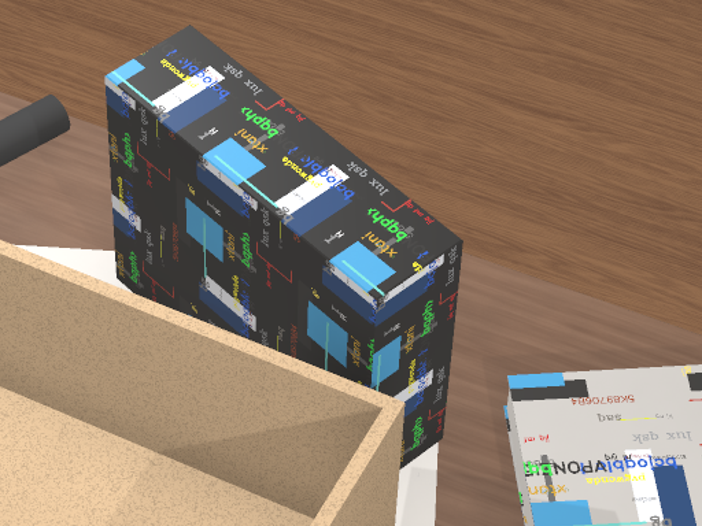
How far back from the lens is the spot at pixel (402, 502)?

1.35 meters

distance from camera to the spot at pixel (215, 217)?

1.31 meters

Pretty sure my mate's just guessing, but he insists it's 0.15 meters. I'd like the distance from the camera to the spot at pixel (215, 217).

1.31 meters

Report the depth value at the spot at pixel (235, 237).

1.31 meters

